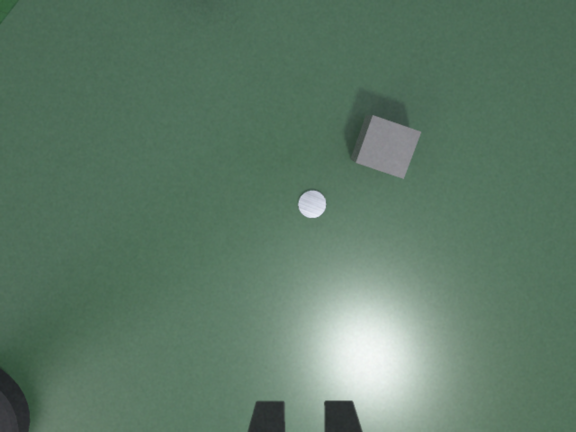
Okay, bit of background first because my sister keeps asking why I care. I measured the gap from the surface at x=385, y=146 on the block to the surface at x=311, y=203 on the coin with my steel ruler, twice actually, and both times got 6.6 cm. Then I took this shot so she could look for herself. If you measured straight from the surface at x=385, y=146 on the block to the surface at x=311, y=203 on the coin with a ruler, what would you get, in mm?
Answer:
66 millimetres.
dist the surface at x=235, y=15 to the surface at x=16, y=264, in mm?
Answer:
228 millimetres.
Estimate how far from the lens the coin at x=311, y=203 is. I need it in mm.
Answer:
360 millimetres.
